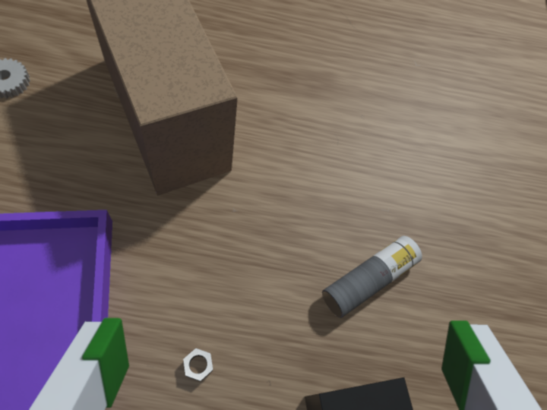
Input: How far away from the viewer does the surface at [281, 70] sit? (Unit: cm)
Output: 38.3 cm.
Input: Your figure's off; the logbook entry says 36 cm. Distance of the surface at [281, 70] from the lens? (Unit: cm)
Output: 36 cm.
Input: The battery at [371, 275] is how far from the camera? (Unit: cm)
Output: 27.9 cm.
